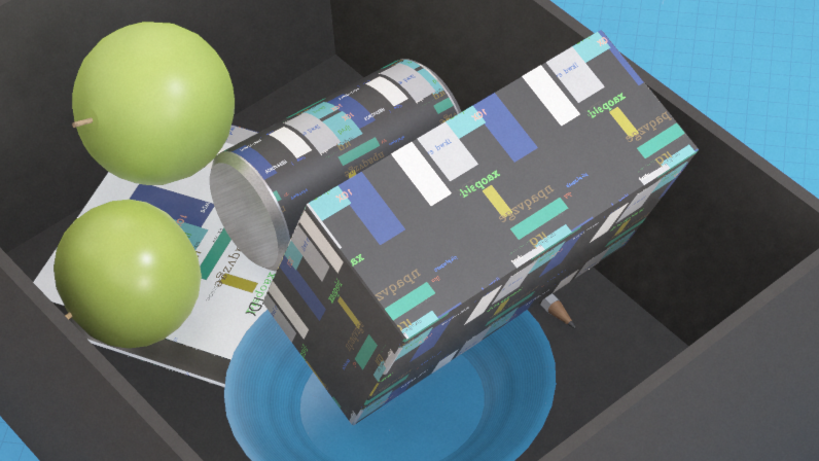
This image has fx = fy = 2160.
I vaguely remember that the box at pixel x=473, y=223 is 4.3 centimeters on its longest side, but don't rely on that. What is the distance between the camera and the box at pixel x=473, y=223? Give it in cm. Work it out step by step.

True size ≈ 20.1 cm
Endpoints: (291, 340), (656, 98)
Apparent size = √((656 - 291)² + (340 - 98)²) = 438 px
Depth = focal length × true size / apparent size = 2160 × 20.1 / 438 = 99.1 cm
